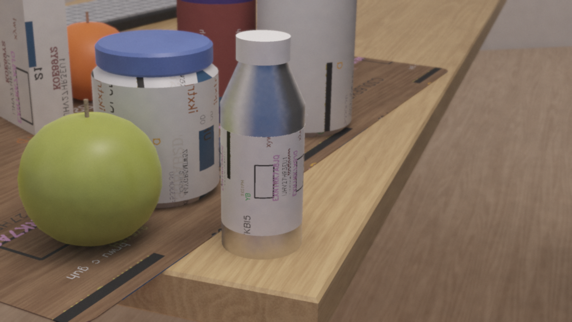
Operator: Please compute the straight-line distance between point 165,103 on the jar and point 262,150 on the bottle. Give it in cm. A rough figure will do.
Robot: 9 cm
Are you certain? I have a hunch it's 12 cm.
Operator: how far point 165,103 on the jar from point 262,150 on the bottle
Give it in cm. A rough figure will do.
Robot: 9 cm
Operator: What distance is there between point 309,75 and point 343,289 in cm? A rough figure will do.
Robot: 22 cm
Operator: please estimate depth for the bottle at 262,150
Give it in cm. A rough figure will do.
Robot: 45 cm
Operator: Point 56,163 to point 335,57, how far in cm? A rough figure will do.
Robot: 28 cm
